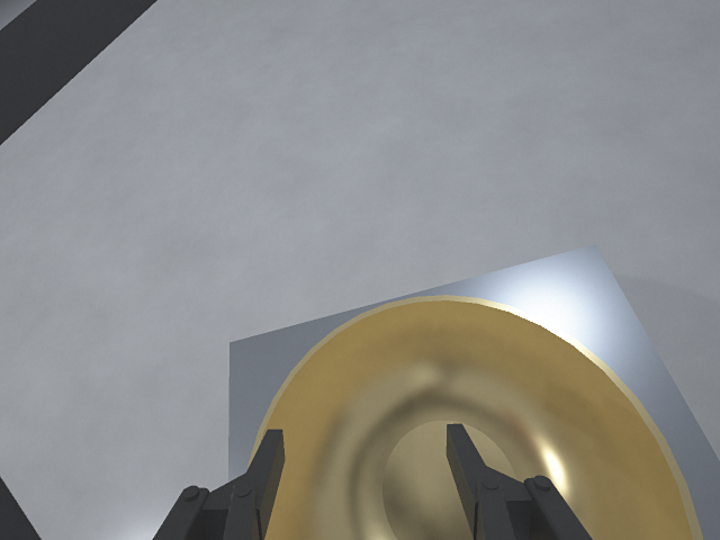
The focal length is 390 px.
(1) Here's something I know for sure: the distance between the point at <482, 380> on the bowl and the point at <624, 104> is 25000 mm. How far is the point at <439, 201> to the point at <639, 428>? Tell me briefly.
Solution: Just about 190 mm.
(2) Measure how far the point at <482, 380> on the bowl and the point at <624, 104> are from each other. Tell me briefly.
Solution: That 25000 mm doesn't fit this picture. I'd estimate 241 mm.
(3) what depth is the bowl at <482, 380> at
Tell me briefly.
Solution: Around 218 mm.
